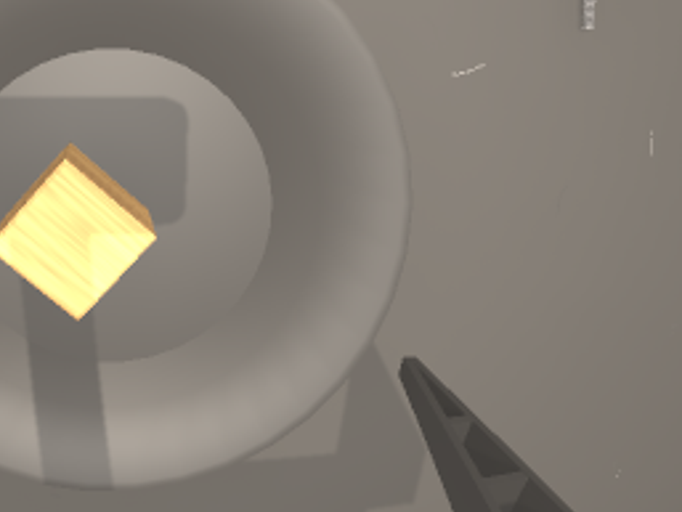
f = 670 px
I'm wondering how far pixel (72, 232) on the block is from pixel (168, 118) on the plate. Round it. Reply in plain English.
In the real scene, pixel (168, 118) on the plate and pixel (72, 232) on the block are separated by 0.04 m, point to point.
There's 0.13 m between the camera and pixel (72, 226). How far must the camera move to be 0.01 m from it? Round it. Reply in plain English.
That comes to 0.12 m.
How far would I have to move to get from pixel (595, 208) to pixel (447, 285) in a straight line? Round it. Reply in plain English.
From pixel (595, 208) to pixel (447, 285) it is 0.06 m.
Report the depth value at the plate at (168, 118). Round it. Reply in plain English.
Measured from the camera, the plate at (168, 118) is 0.15 m away.
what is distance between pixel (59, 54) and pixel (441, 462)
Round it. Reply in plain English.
The distance from pixel (59, 54) to pixel (441, 462) is 0.13 m.
